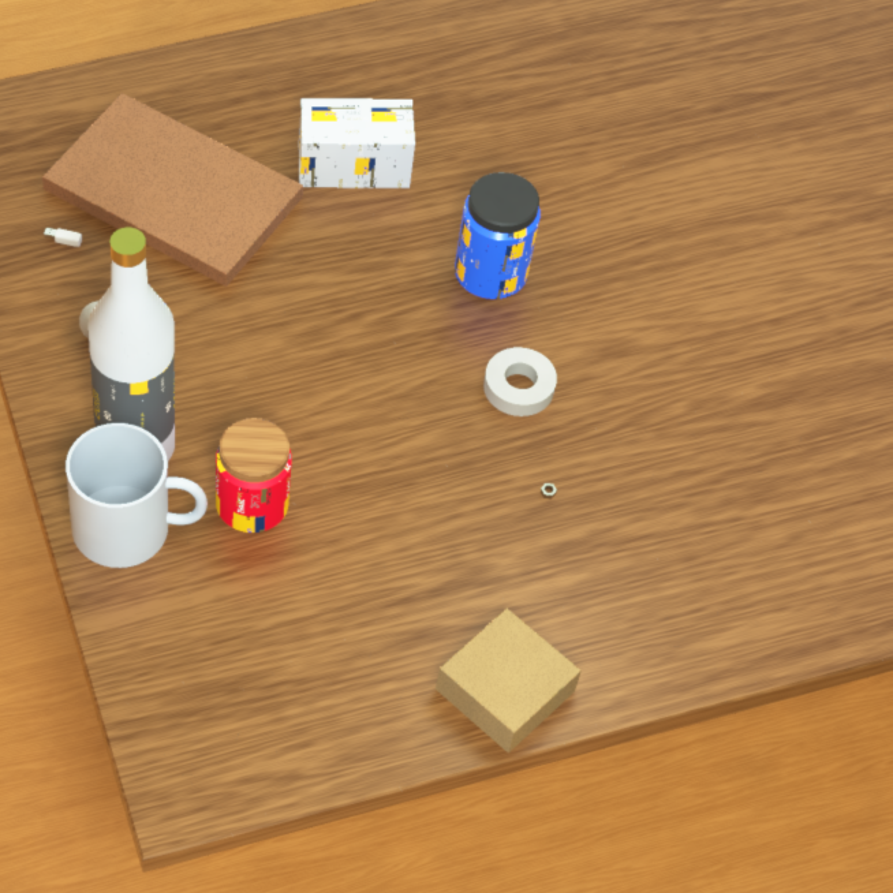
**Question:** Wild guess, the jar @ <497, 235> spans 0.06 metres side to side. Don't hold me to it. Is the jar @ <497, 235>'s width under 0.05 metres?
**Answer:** No.

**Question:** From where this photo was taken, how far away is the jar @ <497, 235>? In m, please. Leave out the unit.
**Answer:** 2.1

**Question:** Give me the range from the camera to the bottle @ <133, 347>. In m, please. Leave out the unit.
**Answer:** 1.9

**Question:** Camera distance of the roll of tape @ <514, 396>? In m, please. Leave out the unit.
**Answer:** 2.09

